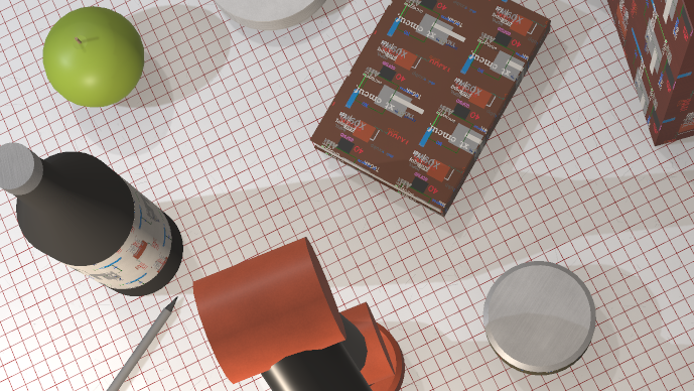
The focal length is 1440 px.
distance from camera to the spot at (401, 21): 1.174 m
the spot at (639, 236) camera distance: 1.139 m
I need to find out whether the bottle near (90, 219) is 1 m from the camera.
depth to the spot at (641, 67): 1.106 m
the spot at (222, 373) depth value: 1.156 m
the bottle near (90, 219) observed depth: 0.978 m
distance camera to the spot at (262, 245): 1.175 m
